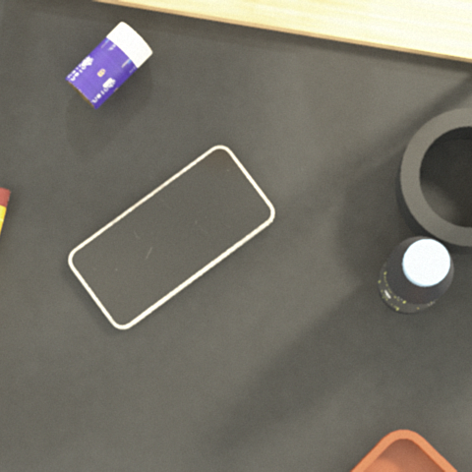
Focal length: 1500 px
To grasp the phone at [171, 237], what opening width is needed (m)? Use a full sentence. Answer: The width across the phone at [171, 237] works out to 0.072 meters.
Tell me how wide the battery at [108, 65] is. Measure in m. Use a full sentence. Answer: The battery at [108, 65] has a width of 0.032 meters.
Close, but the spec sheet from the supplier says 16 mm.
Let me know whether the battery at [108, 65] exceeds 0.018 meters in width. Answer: No.
